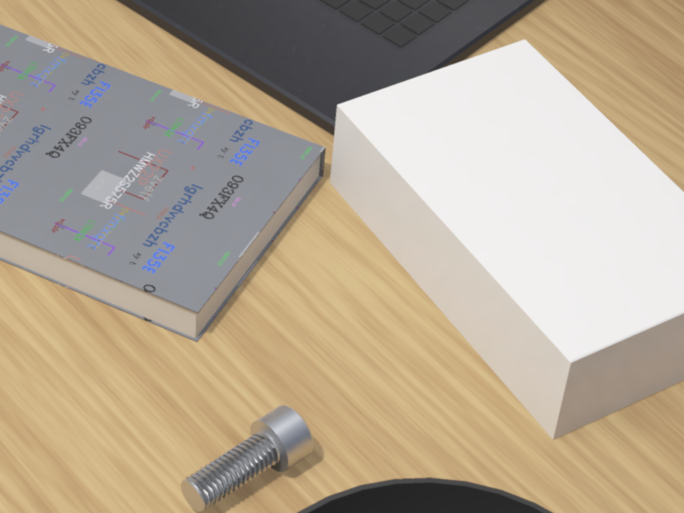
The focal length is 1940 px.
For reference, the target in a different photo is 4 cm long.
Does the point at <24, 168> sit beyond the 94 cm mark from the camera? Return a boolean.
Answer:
True
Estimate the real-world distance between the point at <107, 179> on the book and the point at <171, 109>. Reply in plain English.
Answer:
I'd say 8 cm.
